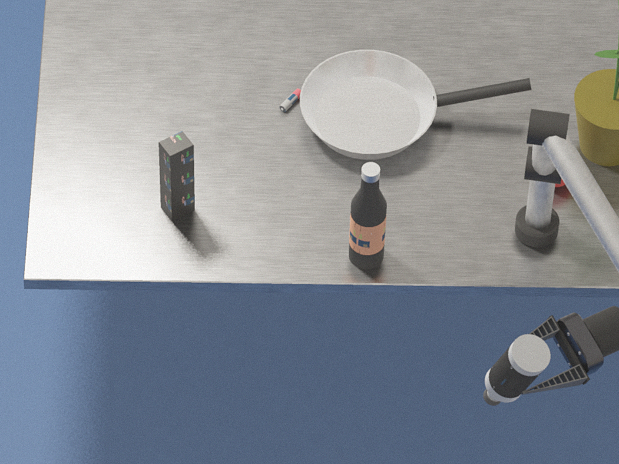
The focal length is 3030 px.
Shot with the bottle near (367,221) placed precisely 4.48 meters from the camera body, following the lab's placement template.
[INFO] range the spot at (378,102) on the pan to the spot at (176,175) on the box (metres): 0.4
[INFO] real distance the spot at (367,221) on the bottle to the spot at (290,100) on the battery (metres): 0.36
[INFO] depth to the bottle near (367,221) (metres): 4.48
